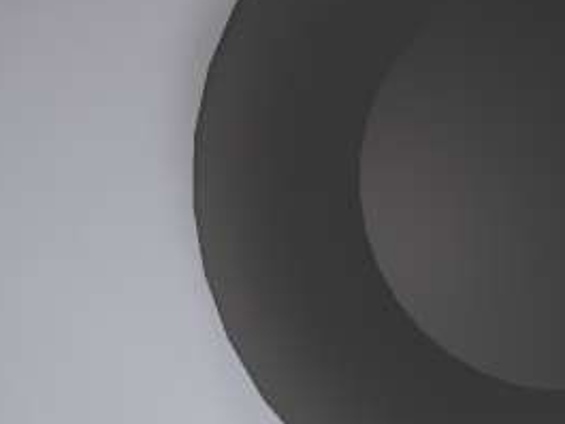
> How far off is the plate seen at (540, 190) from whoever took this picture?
Estimated at 26.2 cm.
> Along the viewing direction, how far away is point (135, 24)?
27.3 cm or so.
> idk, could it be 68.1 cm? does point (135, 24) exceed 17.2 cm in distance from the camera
yes
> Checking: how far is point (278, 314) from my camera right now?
It's about 25.1 cm away.
